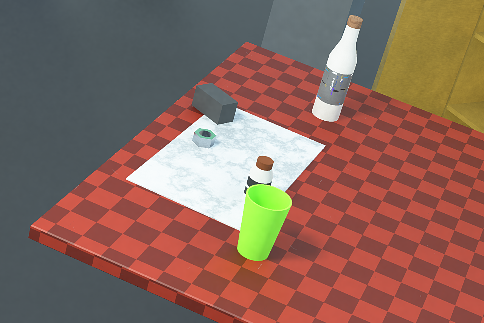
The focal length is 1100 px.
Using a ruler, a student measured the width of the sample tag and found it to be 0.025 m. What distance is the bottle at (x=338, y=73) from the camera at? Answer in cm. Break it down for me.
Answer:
True span ~ 5.8 cm
Edge pixels: (326, 63), (353, 72)
Span in the image = sqrt((353 - 326)**2 + (72 - 63)**2) = 28 px
Distance from the camera = focal length * true span / span in the image = 1100 * 5.8 / 28 = 227.9 cm
